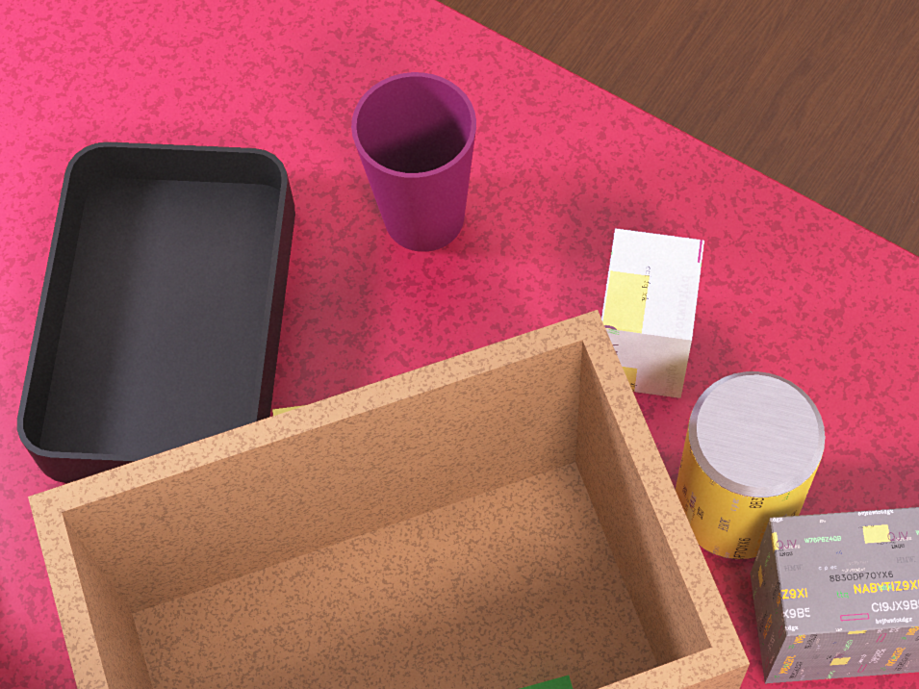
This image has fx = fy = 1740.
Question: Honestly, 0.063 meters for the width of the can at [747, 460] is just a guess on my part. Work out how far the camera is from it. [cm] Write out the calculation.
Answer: Actual size ≈ 7.0 cm
Edge pixels: (685, 444), (810, 486)
Size in the image = √((810 - 685)² + (486 - 444)²) = 132 px
Distance = focal length × actual size / size in the image = 1740 × 7.0 / 132 = 92.3 cm
